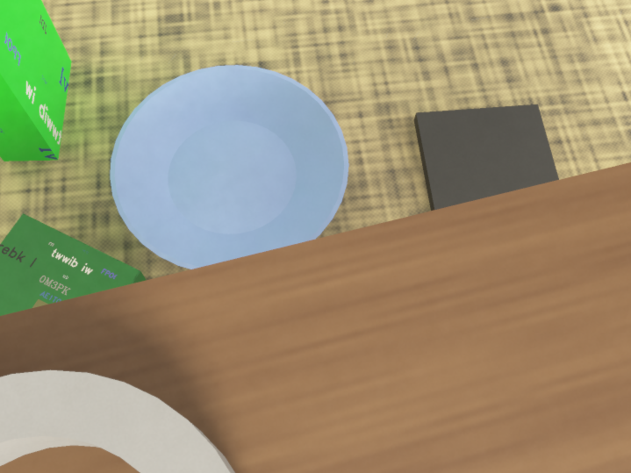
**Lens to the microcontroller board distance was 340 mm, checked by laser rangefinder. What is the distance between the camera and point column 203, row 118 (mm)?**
450 mm.

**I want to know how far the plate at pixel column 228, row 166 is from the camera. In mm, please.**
438 mm.

